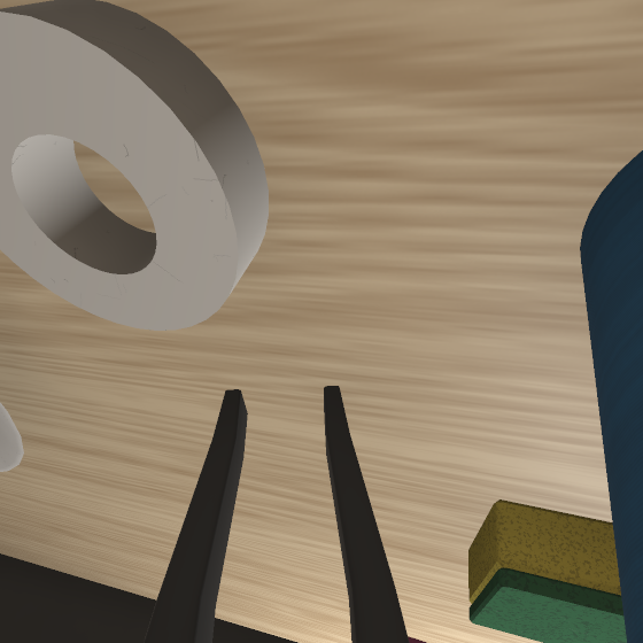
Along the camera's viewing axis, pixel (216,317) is 0.128 m out.
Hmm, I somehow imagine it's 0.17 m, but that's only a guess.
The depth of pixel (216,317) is 0.128 m.
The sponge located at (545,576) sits 0.14 m from the camera.
